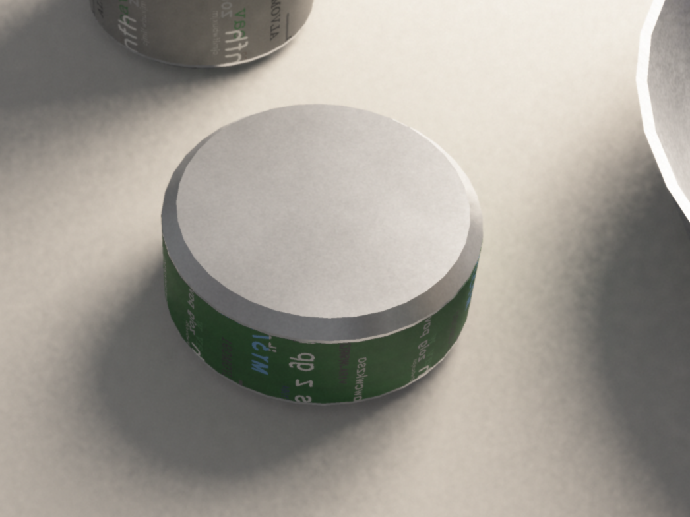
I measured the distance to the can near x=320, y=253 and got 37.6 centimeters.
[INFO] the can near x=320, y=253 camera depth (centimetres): 37.6
